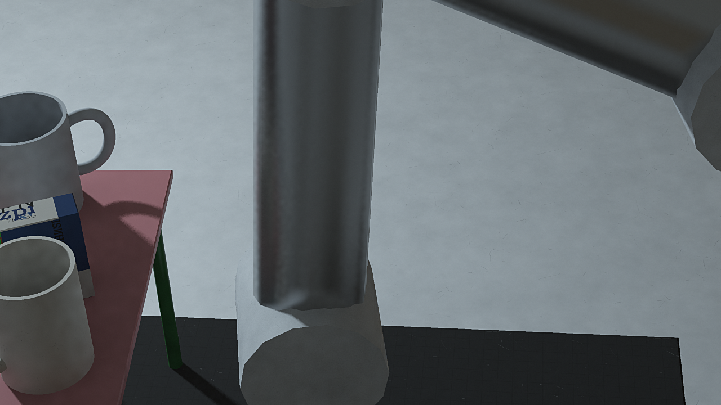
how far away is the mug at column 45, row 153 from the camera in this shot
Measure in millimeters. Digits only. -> 1114
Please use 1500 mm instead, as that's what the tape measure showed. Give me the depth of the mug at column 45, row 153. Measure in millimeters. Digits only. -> 1500
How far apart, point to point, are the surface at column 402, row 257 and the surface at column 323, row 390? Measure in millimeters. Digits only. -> 1947
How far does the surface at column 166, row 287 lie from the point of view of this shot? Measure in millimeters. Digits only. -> 1681
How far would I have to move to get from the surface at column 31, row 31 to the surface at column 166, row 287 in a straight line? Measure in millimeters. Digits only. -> 2668
